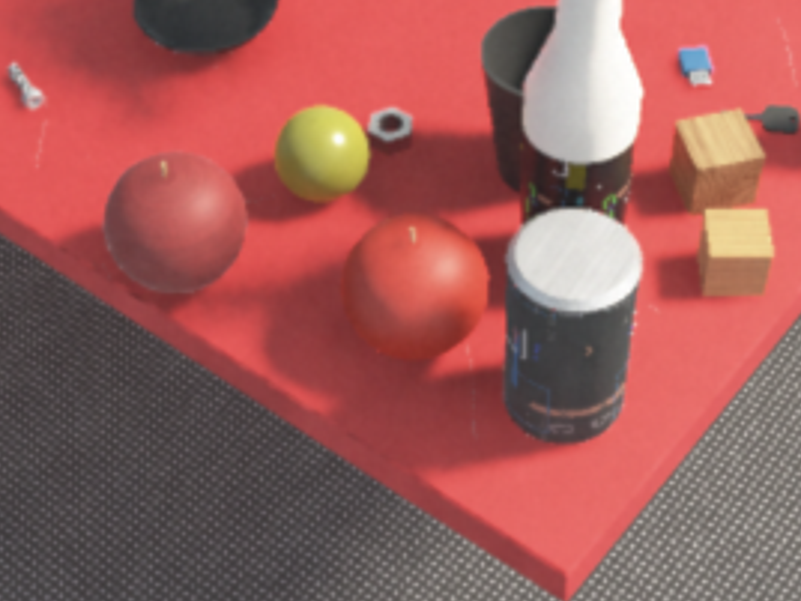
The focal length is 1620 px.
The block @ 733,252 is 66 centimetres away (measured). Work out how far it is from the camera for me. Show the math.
Distance = 66.0 cm (given)
No estimate is needed, so the answer is 66.0 cm.
